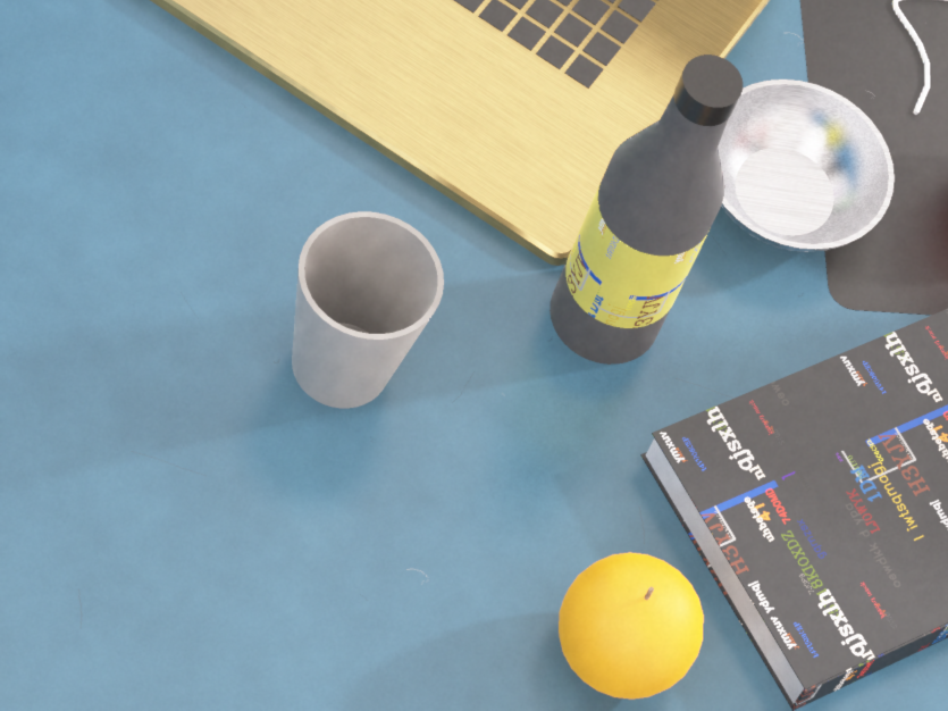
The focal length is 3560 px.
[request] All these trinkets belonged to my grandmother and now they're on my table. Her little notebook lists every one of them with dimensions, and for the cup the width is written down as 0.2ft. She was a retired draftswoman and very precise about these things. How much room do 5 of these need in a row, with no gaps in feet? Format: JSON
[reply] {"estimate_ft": 1}
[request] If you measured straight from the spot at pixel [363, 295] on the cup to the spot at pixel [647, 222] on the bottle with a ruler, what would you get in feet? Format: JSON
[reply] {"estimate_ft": 0.5}
